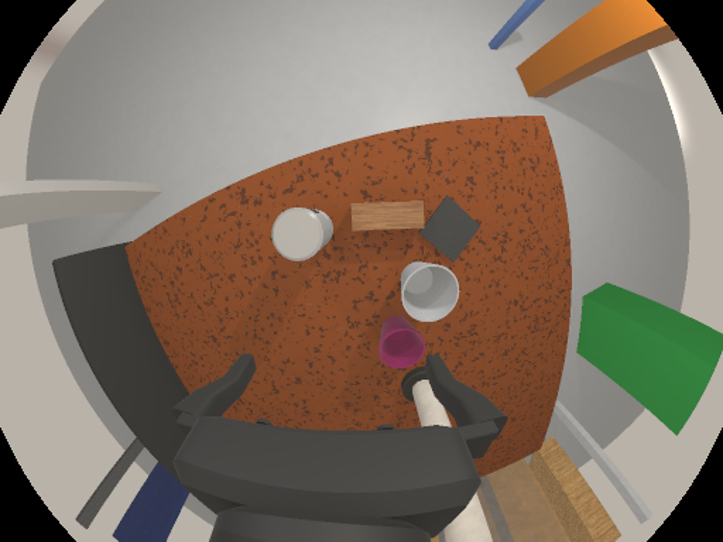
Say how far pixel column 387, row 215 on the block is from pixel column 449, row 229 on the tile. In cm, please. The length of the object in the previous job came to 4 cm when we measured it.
11.8 cm

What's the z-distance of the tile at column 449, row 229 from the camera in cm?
40 cm

